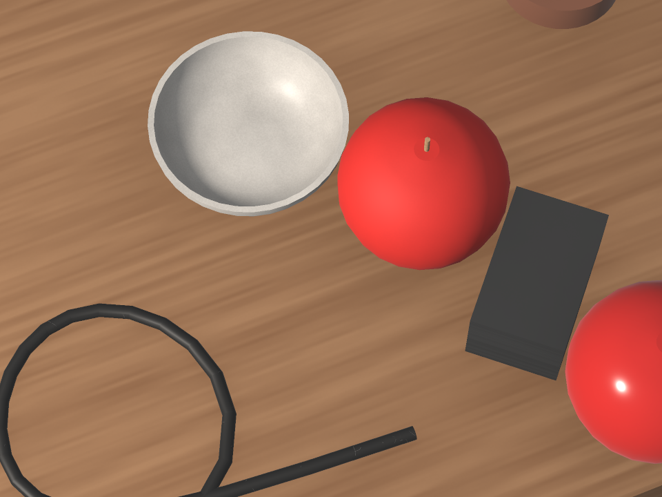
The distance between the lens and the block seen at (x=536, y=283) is 0.98 m.
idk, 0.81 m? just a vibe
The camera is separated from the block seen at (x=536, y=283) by 0.98 m.
